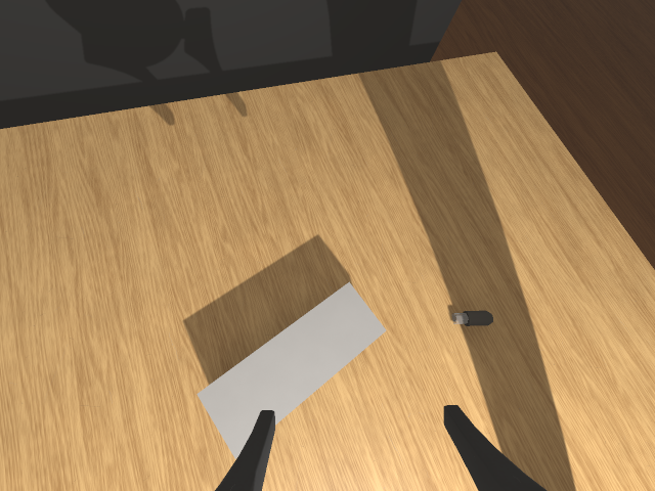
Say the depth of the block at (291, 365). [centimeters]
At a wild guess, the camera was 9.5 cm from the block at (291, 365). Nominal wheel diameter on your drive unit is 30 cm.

Relative to the camera, the block at (291, 365) sits at a depth of 26.6 cm.

